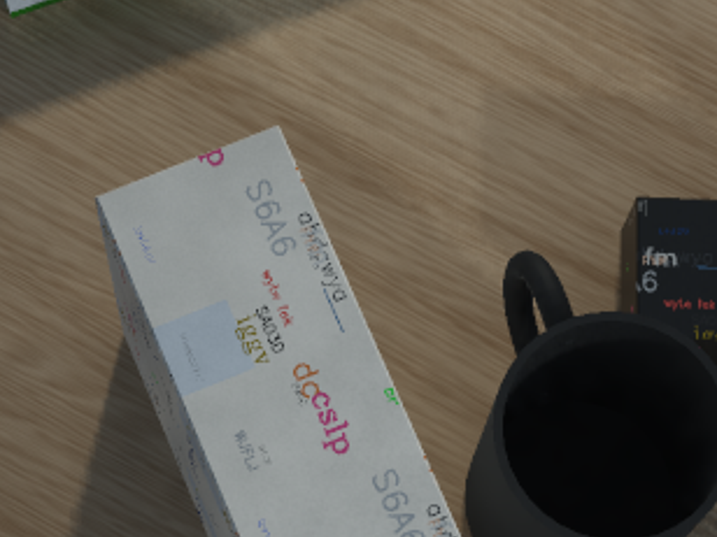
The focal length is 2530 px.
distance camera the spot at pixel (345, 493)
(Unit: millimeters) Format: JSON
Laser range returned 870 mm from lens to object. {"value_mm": 870}
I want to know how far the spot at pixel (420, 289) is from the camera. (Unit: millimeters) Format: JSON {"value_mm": 1090}
